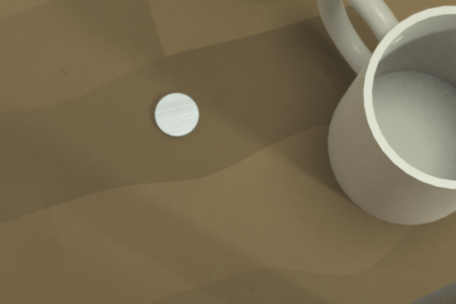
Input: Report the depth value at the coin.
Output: The coin sits 722 millimeters from the camera.
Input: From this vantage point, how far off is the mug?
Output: The range from the camera to the mug is 725 millimeters.
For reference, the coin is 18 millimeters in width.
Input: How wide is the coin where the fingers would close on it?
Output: In reality, the coin is 18 millimeters wide.
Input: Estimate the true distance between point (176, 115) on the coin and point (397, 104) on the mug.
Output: A straight line from point (176, 115) on the coin to point (397, 104) on the mug would be 91 millimeters long.
